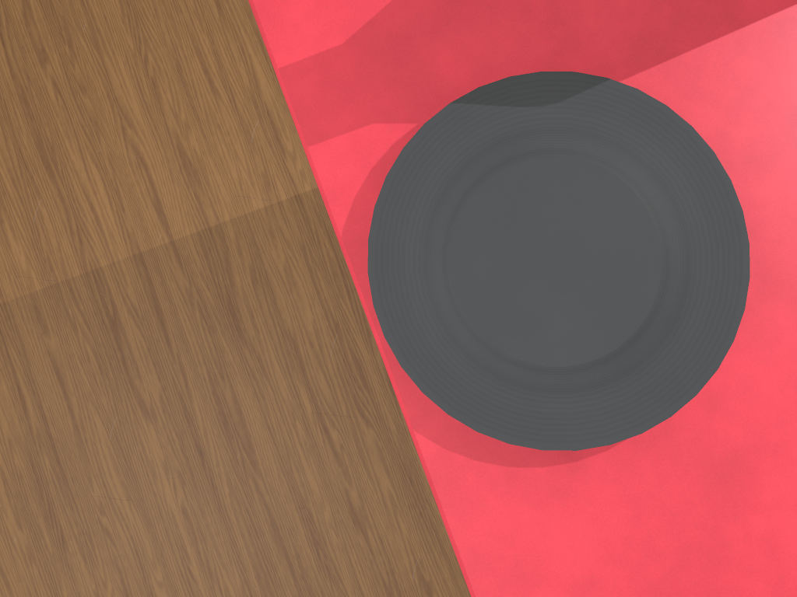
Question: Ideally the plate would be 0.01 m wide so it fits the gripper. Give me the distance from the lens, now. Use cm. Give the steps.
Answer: Physical size ~ 18.1 cm
Endpoints: (368, 261), (749, 261)
Apparent size = 749 - 368 = 381 px
Focal length ~ 1020 px
Depth = focal length * physical size / apparent size = 1020 * 18.1 / 381 = 48.5 cm
